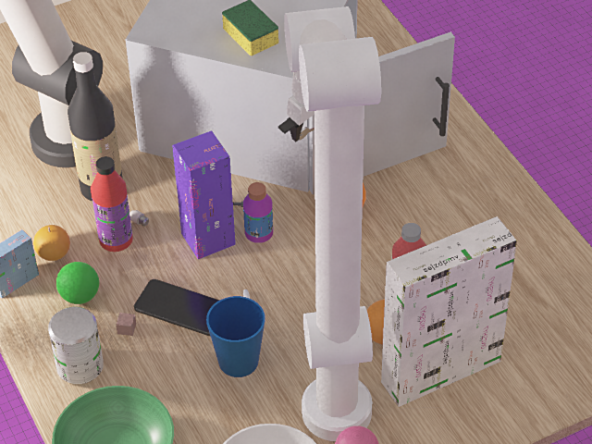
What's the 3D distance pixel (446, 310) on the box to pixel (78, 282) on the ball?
Approx. 0.61m

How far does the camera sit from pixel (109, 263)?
Approx. 2.68m

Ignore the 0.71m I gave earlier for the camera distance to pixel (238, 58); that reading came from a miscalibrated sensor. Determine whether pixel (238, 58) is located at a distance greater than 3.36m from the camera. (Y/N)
N

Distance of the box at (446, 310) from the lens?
Approx. 2.36m

